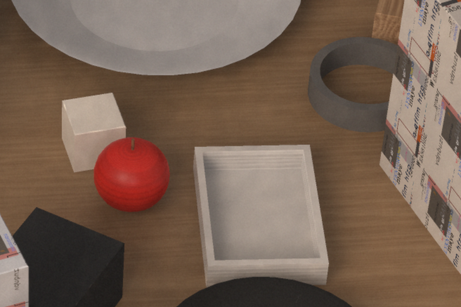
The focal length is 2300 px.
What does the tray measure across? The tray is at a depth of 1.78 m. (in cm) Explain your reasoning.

Depth = 178.0 cm (from the question)
Opposite edges: (198, 217), (320, 214)
Apparent size = √((320 - 198)² + (217 - 214)²) = 122 px
Actual size = depth × apparent size / focal length = 178.0 × 122 / 2300 = 9.4 cm
